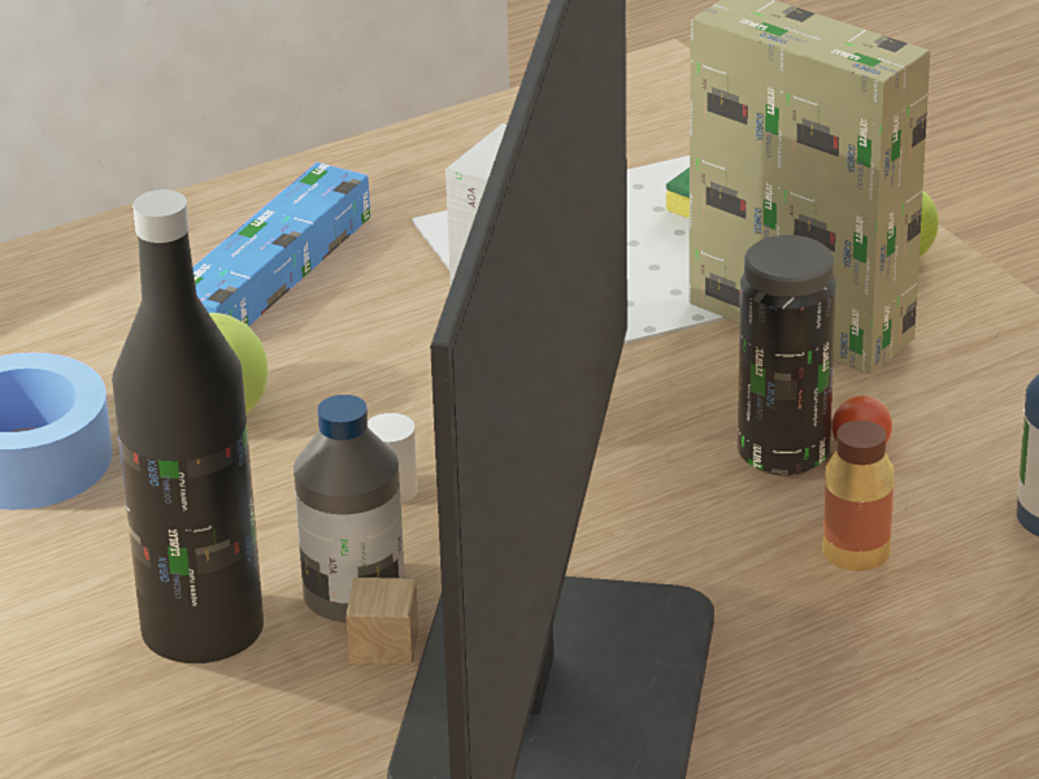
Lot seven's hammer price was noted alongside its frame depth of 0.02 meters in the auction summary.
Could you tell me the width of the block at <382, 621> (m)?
approximately 0.04 meters
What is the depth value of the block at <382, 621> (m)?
approximately 1.88 meters
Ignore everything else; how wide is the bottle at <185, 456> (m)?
approximately 0.07 meters
